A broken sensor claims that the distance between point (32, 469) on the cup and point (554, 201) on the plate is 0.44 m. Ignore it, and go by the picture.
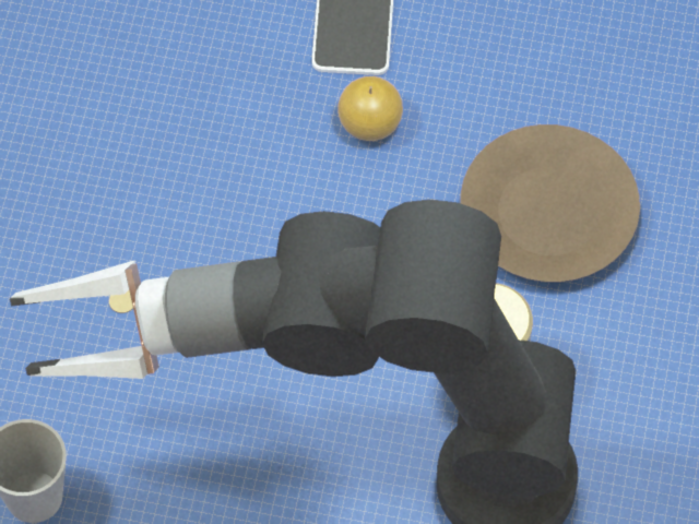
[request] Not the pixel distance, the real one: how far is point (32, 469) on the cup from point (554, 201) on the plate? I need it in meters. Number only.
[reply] 0.55
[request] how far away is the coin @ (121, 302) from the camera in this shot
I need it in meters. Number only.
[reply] 2.62
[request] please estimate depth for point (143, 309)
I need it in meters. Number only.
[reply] 2.33
